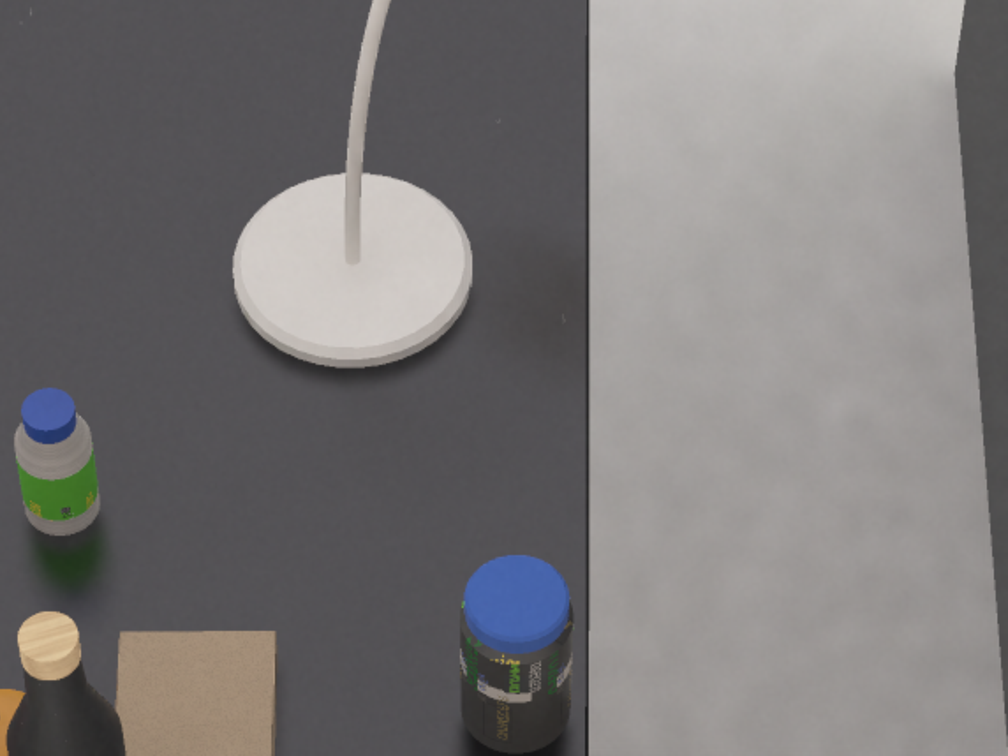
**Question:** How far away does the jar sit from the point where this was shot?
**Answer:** 2.03m

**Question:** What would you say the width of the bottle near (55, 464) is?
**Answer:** 0.04m

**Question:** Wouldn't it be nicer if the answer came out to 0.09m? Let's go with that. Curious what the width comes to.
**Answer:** 0.04m

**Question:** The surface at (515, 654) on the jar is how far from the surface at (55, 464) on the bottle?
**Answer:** 0.3m

